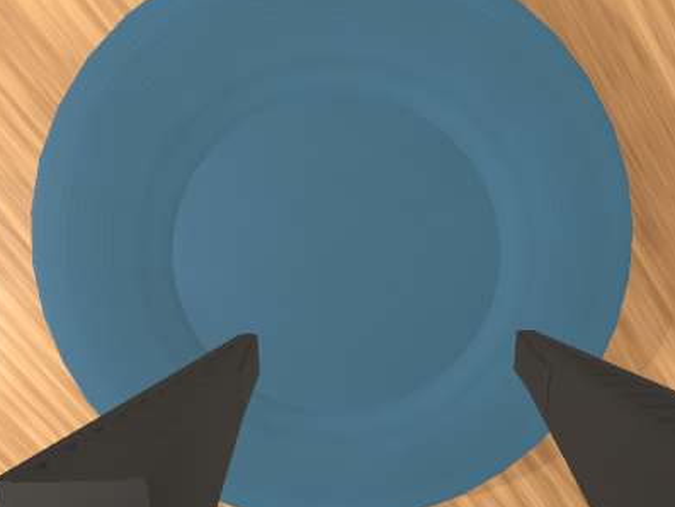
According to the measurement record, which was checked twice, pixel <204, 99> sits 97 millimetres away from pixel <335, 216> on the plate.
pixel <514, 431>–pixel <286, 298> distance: 169 millimetres
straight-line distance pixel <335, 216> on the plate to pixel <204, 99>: 97 millimetres
